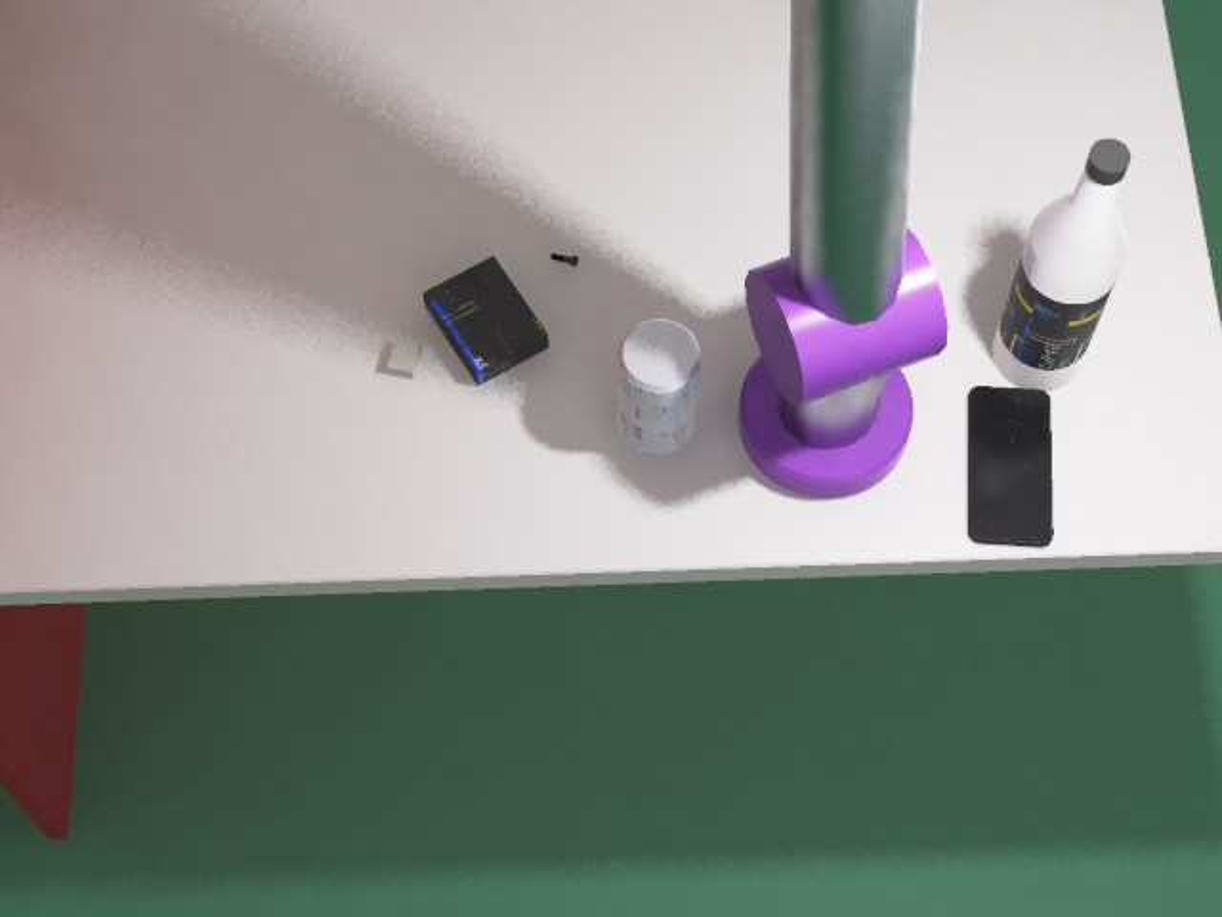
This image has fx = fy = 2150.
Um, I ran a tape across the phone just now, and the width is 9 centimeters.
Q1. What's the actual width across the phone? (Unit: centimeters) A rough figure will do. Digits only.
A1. 9

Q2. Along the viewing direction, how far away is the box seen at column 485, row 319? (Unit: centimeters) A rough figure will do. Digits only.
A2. 241

